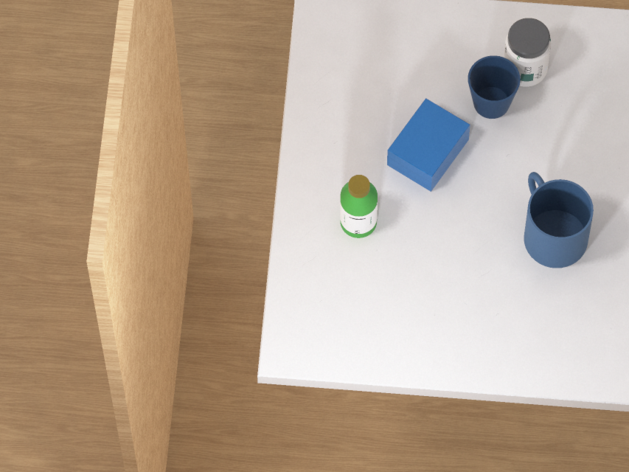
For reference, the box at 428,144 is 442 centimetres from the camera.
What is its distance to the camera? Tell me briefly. That's 442 centimetres.
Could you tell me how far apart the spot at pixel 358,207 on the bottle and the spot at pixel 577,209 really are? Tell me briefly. 31 centimetres
